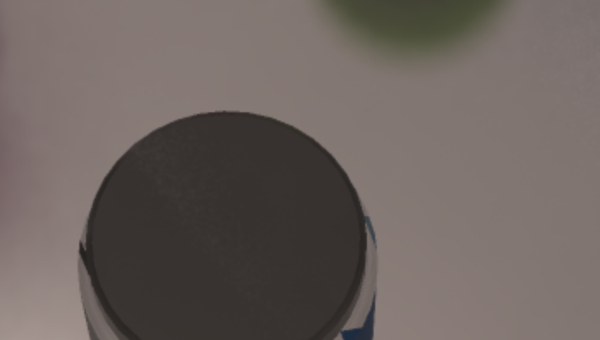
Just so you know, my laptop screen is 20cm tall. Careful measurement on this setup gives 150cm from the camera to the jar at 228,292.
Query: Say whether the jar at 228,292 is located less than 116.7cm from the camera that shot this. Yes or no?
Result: No.
